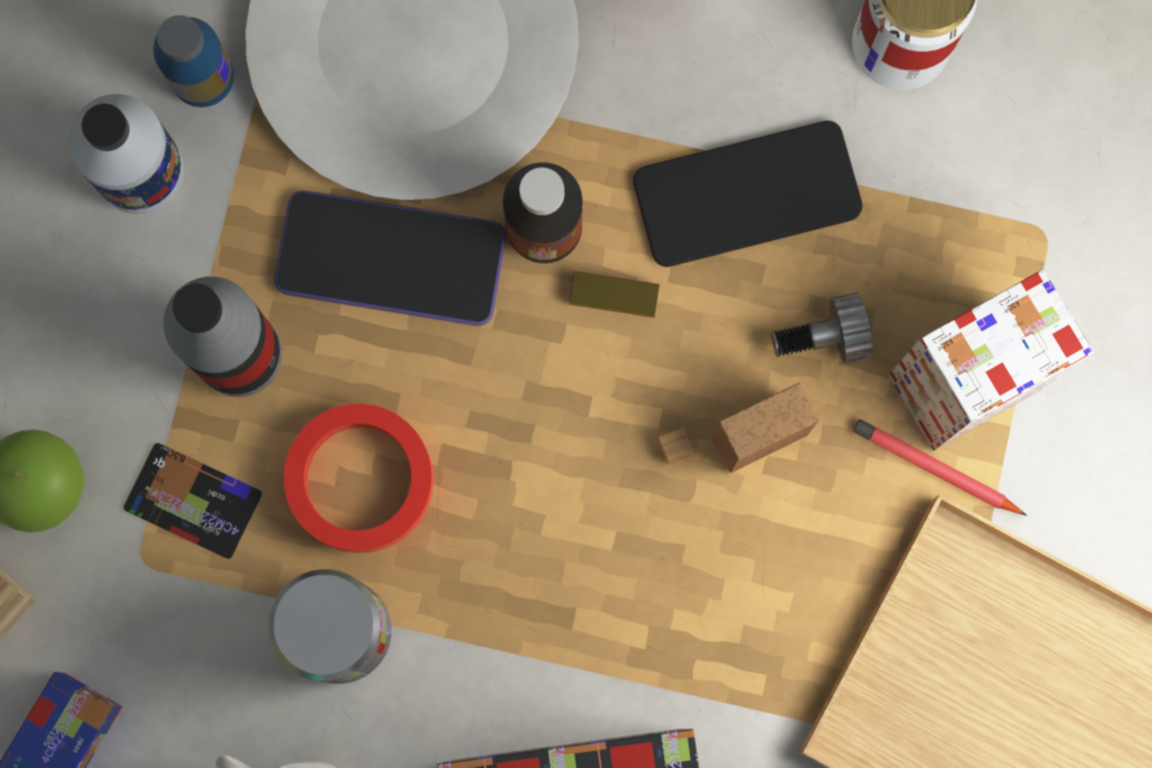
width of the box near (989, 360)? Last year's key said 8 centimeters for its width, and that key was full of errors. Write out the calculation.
Distance: about 154.7 cm
Endpoints: (963, 314), (1014, 403)
Span in the image = sqrt((1014 - 963)^2 + (403 - 314)^2) = 103 px
Focal length: about 2380 px
Real span = distance * span in the image / focal length = 154.7 * 103 / 2380 = 6.7 cm
